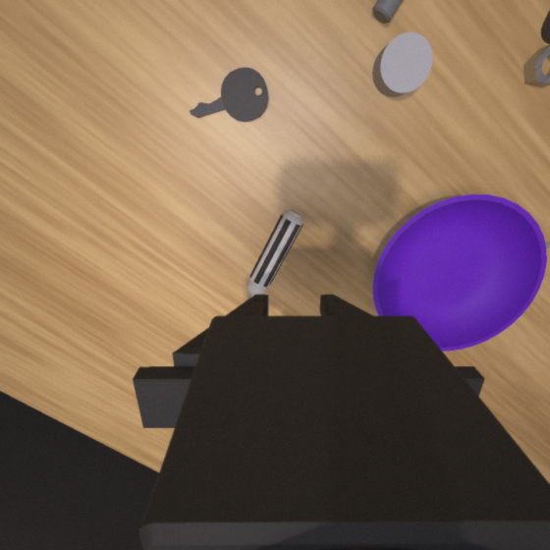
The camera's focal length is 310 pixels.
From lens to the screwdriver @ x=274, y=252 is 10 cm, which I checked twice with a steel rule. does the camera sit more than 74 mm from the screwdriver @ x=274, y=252 Yes
